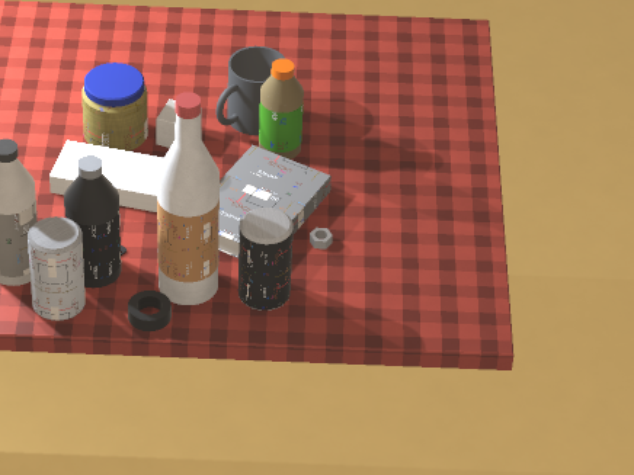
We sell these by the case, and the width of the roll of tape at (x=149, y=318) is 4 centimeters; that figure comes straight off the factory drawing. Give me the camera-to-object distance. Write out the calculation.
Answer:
Real span = 4.0 cm (as stated)
Edge pixels: (128, 310), (170, 310)
Span in the image = 170 − 128 = 42 px
Focal length ≈ 2130 px
Distance from the camera = focal length × real span / span in the image = 2130 × 4.0 / 42 = 202.9 cm
